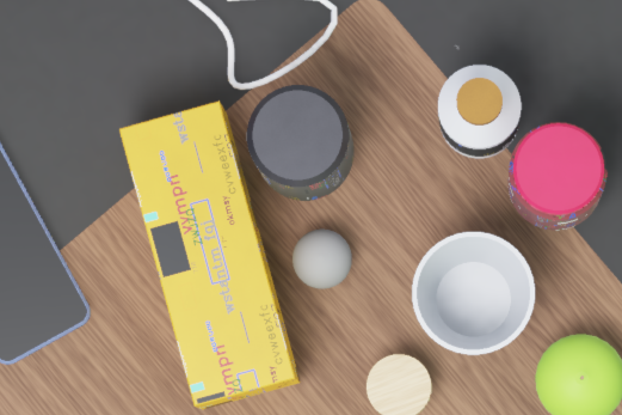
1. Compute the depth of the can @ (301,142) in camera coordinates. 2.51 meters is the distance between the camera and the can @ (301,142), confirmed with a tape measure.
I'll go with the given 2.51 meters.
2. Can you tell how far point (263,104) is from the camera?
The depth is 2.51 meters.
